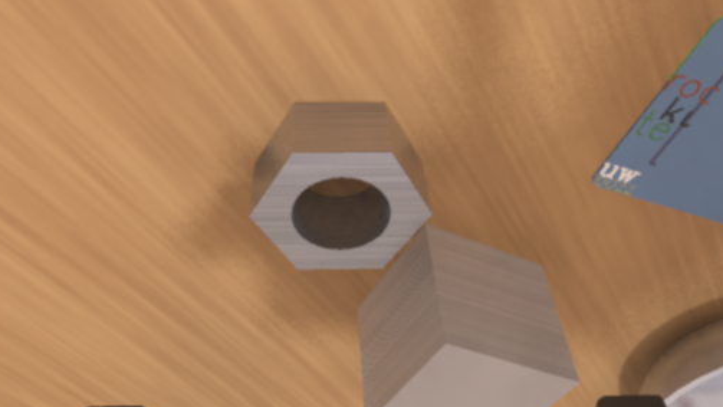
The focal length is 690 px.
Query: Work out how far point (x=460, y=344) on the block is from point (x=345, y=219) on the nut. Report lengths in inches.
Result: 1.7 in
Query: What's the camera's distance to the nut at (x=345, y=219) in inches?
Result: 7.3 in
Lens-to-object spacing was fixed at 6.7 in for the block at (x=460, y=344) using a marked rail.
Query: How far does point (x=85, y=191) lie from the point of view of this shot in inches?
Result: 7.3 in
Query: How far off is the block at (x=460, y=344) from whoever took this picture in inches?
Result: 6.7 in
